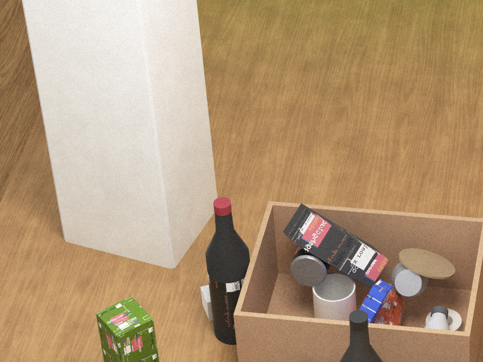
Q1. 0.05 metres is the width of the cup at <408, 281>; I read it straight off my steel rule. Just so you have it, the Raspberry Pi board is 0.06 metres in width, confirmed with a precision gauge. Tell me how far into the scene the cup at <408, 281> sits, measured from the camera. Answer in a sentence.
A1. The depth of the cup at <408, 281> is 2.57 metres.

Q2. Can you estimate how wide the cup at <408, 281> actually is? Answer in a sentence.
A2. The true width of the cup at <408, 281> is 0.05 metres.

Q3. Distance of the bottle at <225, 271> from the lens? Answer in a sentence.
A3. The camera is separated from the bottle at <225, 271> by 2.54 metres.

